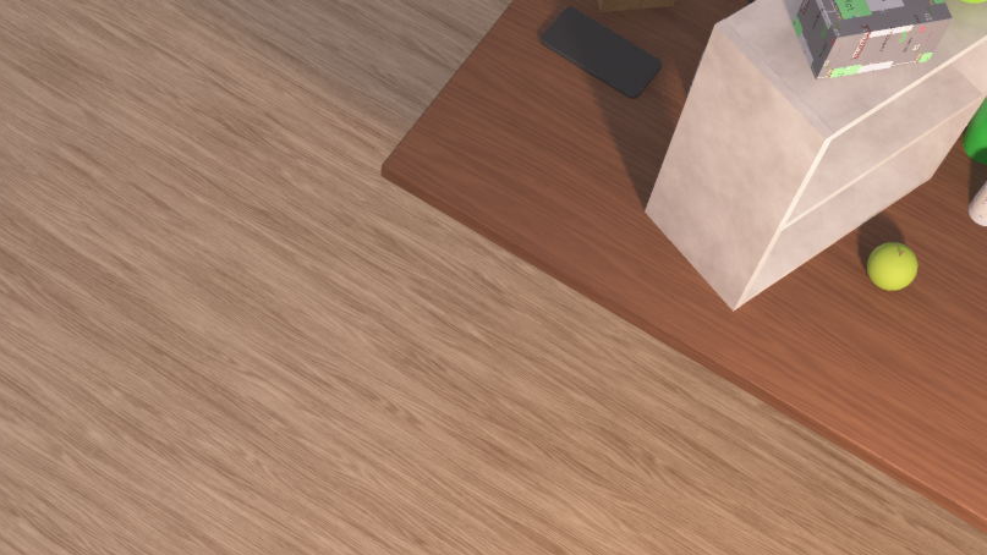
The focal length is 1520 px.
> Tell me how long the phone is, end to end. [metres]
0.15m.
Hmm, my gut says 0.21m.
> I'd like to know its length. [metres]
0.15m.
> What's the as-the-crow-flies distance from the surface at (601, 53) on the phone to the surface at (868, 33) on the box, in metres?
0.57m.
